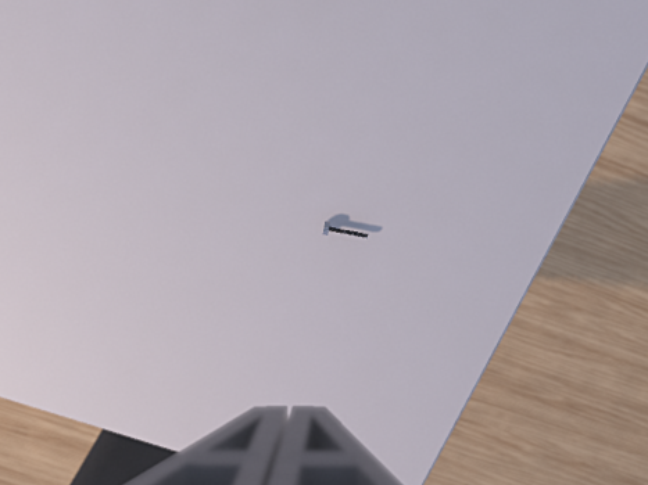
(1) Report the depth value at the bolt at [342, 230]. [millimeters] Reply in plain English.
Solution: Relative to the camera, the bolt at [342, 230] sits at a depth of 358 mm.
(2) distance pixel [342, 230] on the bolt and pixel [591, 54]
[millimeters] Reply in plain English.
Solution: Pixel [342, 230] on the bolt and pixel [591, 54] are 145 mm apart.
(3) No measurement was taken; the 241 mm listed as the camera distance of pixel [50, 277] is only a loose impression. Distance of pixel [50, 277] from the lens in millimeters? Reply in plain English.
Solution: Seen from the camera, pixel [50, 277] lies at a depth of 391 mm.
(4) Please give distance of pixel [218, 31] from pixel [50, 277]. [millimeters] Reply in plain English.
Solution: Between pixel [218, 31] and pixel [50, 277], the distance is 168 mm.
